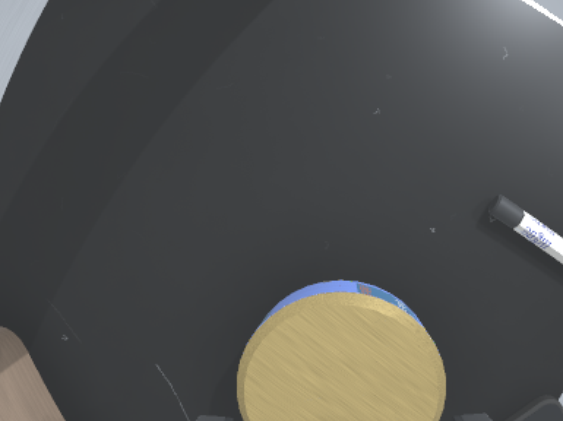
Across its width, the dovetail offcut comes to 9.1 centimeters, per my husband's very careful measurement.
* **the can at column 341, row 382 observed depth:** 15 centimeters
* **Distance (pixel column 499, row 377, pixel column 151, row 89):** 22 centimeters
